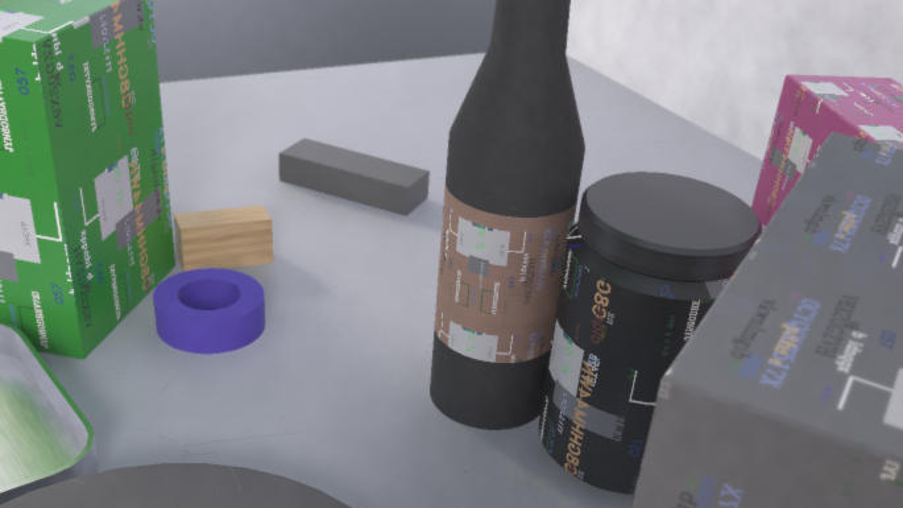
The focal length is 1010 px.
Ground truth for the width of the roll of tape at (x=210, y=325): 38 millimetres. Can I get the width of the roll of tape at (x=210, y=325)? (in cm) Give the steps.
Actual size ≈ 3.8 cm (your figure)
There's nothing to calculate: the width is 3.8 cm.
